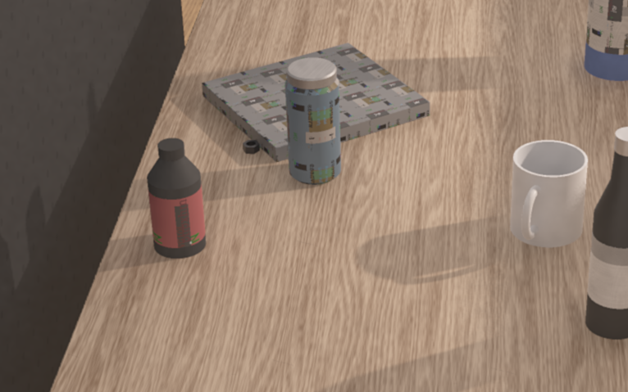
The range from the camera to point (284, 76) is 212 cm.
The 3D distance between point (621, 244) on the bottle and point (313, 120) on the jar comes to 45 cm.
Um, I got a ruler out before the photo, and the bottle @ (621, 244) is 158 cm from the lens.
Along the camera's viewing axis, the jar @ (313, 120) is 188 cm out.
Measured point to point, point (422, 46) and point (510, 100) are 21 cm apart.
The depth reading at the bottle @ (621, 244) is 158 cm.
